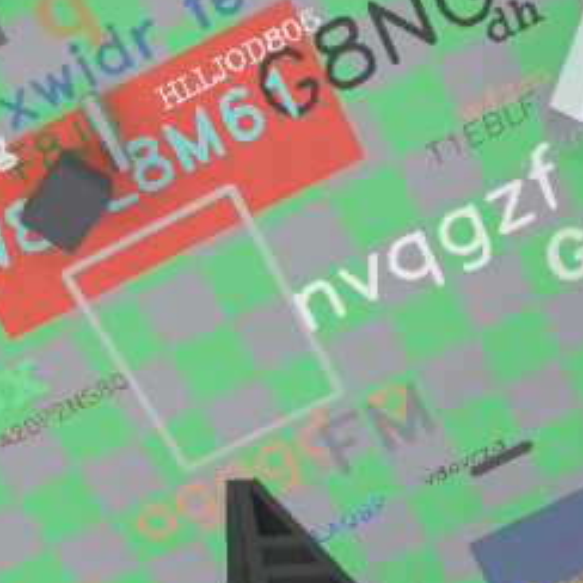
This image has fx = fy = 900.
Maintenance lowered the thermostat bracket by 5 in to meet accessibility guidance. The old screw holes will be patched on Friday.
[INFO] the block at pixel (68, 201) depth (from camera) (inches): 12
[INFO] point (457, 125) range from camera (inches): 13.6
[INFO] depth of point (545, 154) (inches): 14
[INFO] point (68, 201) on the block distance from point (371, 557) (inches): 8.6
